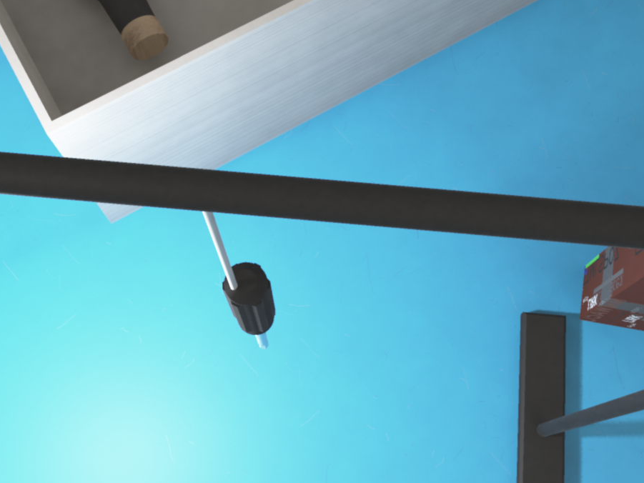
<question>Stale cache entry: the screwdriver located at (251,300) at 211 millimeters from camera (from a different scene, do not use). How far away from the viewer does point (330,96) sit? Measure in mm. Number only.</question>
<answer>669</answer>
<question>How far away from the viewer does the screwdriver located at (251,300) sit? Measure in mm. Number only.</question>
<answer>272</answer>
